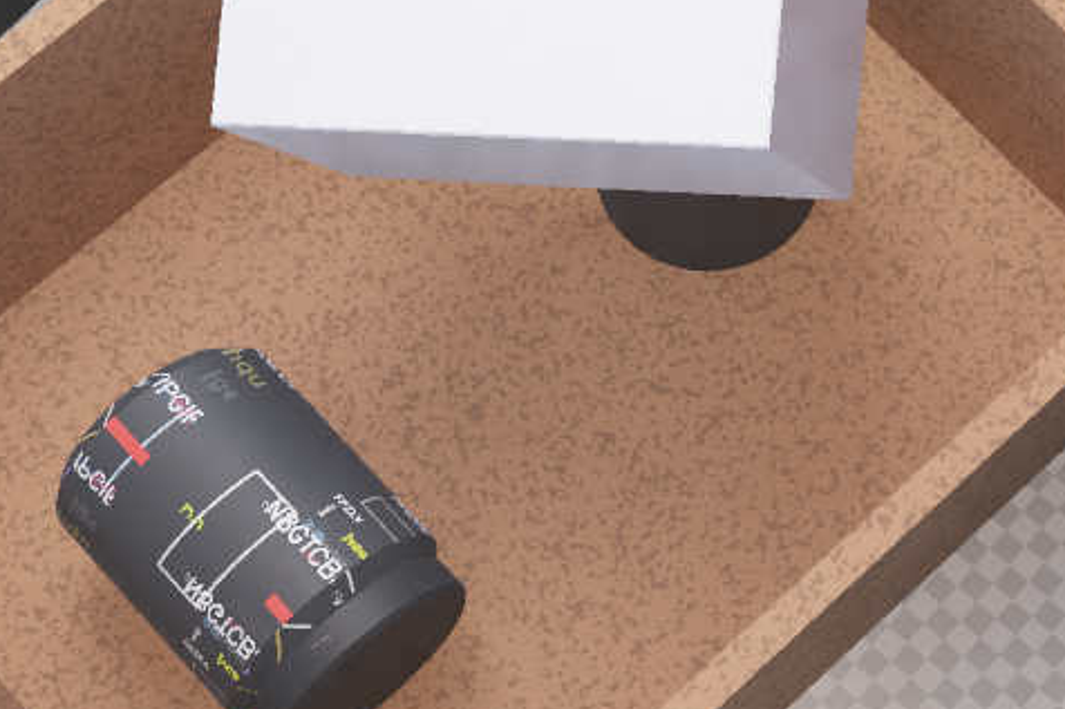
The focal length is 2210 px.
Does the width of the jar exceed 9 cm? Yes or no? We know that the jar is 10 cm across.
yes
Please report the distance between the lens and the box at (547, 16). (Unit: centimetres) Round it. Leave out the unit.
74
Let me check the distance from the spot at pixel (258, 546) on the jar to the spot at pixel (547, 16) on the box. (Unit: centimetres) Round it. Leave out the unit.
23
